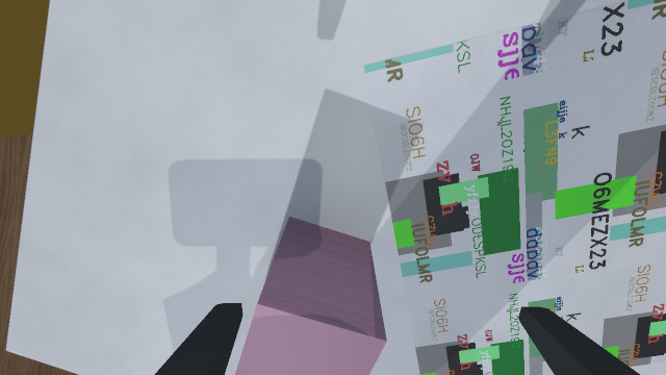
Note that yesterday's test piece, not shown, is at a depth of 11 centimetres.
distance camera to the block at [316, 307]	10.9 centimetres
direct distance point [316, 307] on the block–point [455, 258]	9.6 centimetres
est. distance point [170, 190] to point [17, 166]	137.2 centimetres
